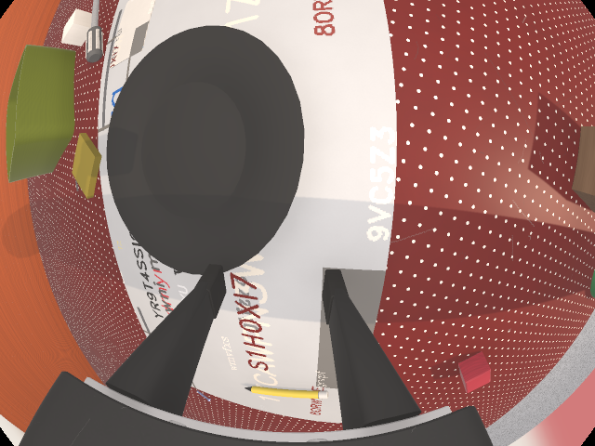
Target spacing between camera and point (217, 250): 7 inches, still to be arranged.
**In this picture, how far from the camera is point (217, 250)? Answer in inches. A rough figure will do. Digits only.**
5

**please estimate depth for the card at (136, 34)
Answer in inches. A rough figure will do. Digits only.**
4

